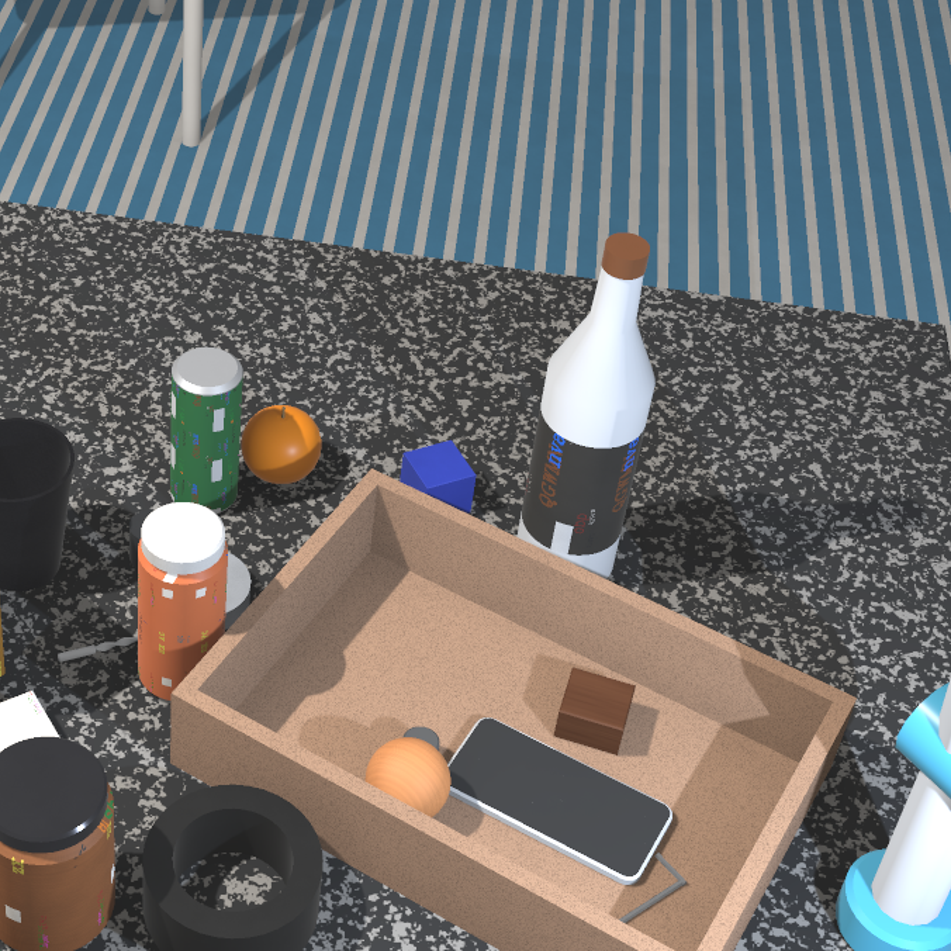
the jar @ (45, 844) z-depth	114.5 centimetres.
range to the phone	131.5 centimetres.
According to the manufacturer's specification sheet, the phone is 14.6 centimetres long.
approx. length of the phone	14.6 centimetres.
